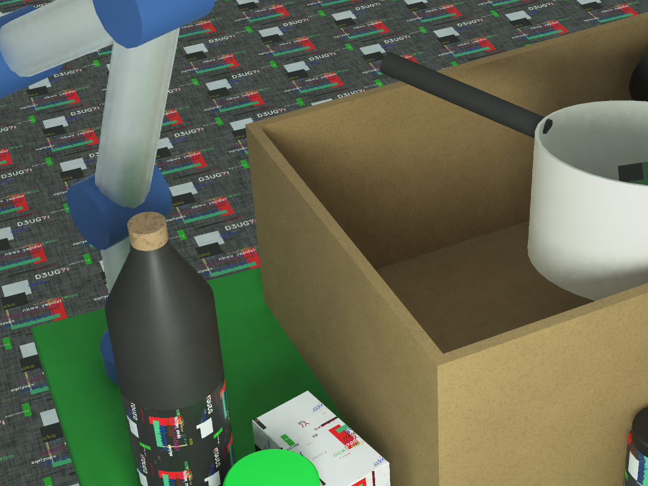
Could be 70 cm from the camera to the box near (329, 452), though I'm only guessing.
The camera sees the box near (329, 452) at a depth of 123 cm.
